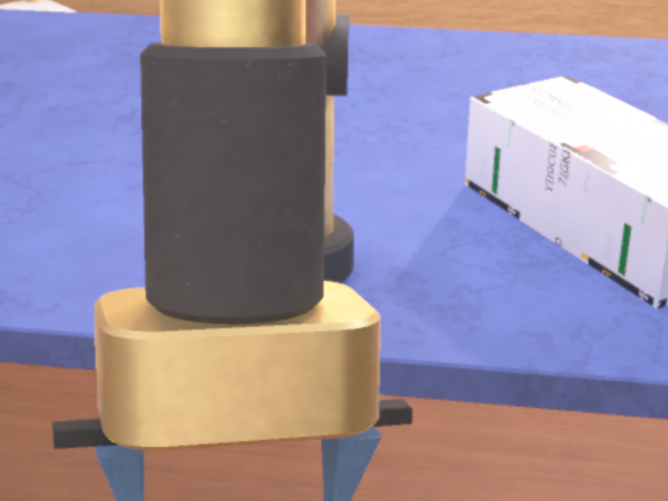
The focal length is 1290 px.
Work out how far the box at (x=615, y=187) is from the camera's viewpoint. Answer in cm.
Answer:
About 91.9 centimetres
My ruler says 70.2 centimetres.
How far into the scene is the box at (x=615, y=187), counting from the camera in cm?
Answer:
70.2 centimetres
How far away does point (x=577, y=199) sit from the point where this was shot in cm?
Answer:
About 73.3 centimetres
